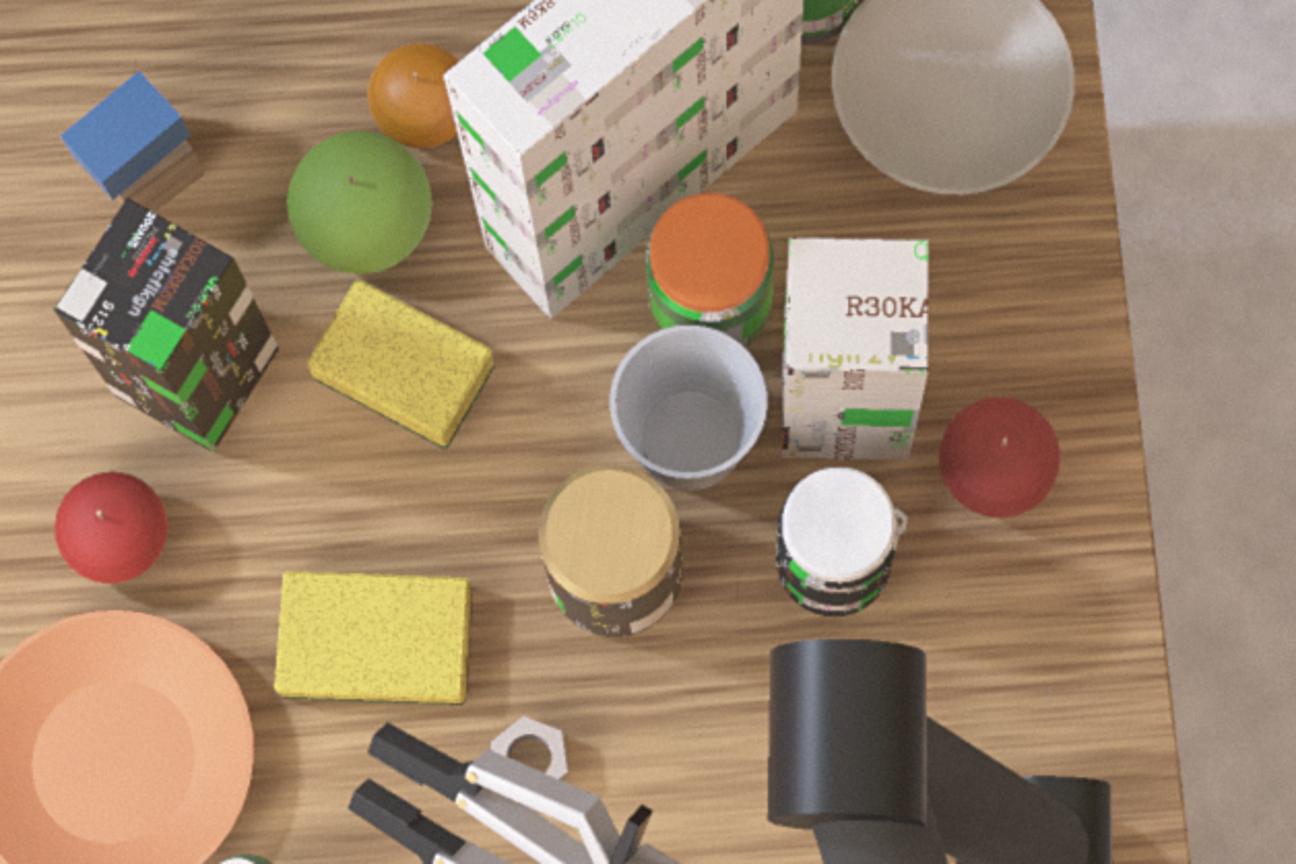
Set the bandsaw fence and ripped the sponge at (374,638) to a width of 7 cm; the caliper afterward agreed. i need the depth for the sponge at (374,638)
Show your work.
Actual size ~ 7.0 cm, as given
Edges: (371, 699), (376, 574)
Apparent size = sqrt((376 - 371)**2 + (699 - 574)**2) = 125 px
Focal length ~ 3410 px
Distance from the camera = focal length * actual size / apparent size = 3410 * 7.0 / 125 = 191.0 cm
